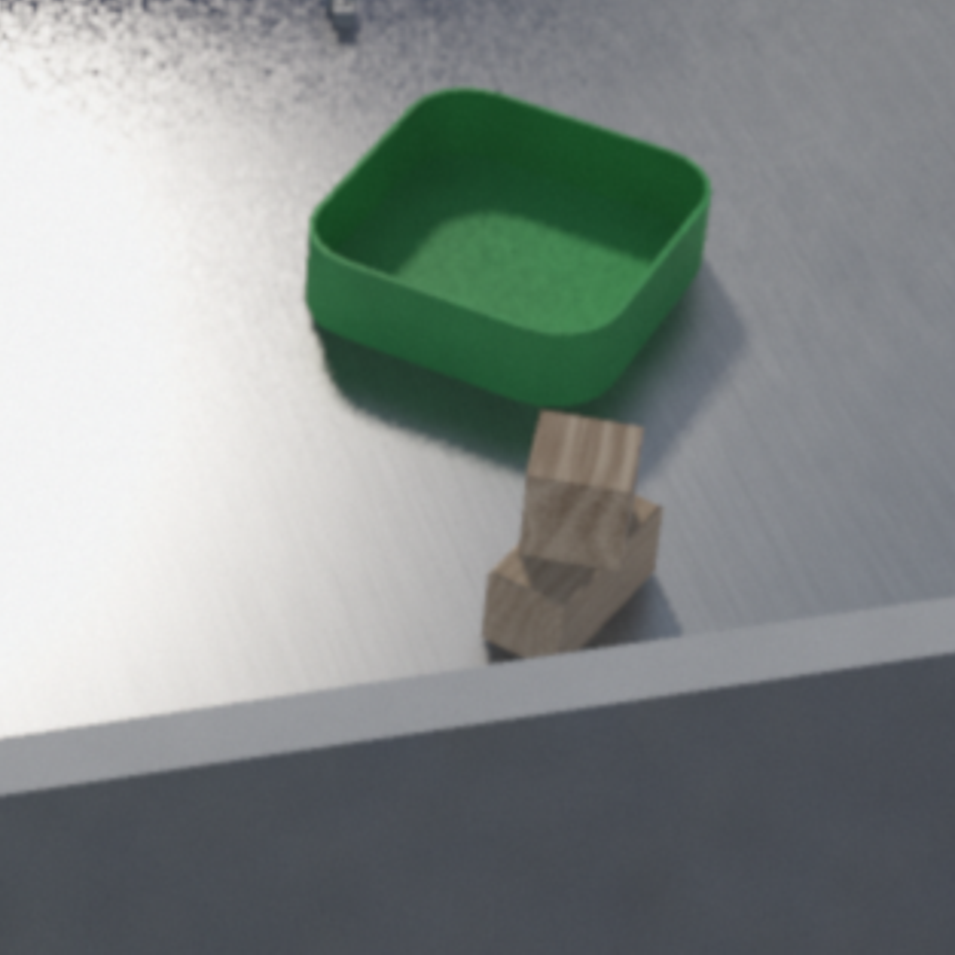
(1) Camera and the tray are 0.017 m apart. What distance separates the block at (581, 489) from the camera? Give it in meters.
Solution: 1.2 m
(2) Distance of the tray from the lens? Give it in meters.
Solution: About 1.4 m, going by the photo. Is 0.017 m a typo?
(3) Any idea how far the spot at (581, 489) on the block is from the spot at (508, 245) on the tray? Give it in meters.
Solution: 0.2 m
